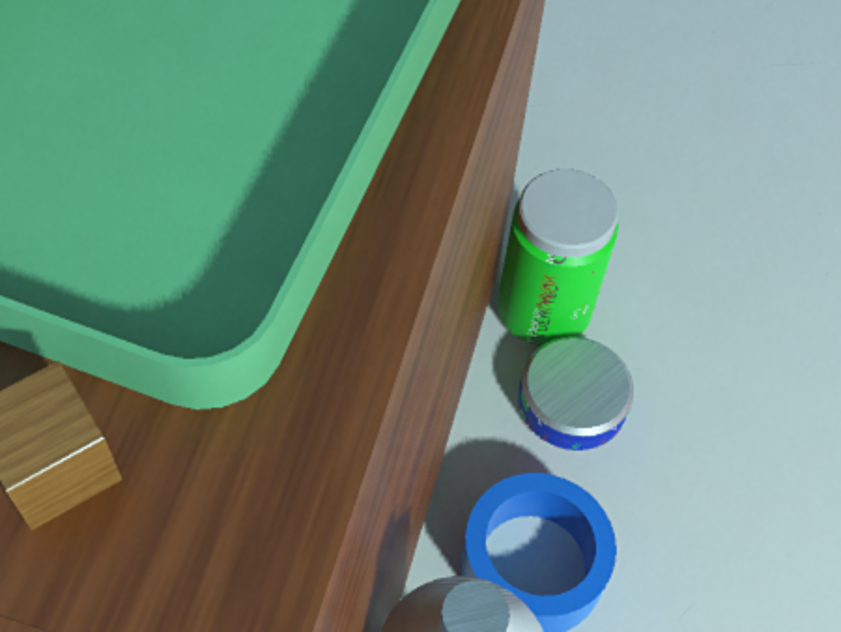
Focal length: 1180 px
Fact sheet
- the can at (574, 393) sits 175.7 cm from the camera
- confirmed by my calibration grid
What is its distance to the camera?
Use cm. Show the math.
Depth = 175.7 cm (as stated)
So the depth is 175.7 cm.
